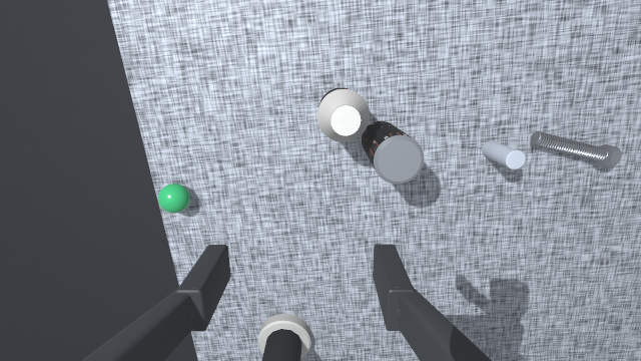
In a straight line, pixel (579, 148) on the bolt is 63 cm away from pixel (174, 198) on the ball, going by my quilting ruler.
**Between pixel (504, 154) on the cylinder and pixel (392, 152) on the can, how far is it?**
19.6 cm.

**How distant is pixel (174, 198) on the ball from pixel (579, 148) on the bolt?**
63 cm.

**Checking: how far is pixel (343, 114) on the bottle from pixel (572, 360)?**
70 cm.

